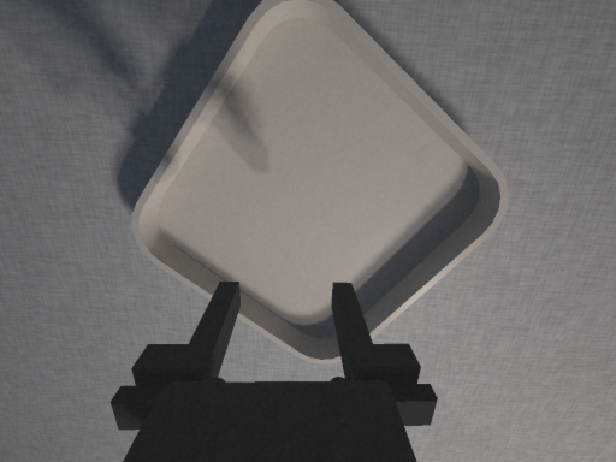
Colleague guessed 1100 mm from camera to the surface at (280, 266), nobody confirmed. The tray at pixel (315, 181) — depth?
193 mm from the camera.

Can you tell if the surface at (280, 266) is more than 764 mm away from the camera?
No.

